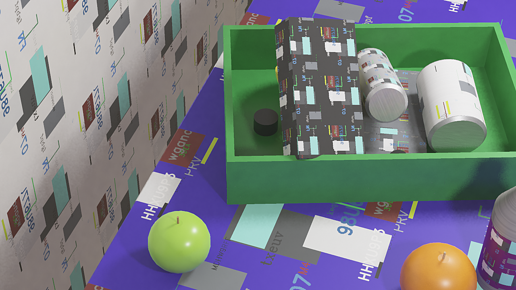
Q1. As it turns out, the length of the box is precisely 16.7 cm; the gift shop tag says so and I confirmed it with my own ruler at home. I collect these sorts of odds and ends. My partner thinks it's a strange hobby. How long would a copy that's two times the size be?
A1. 33.4 cm

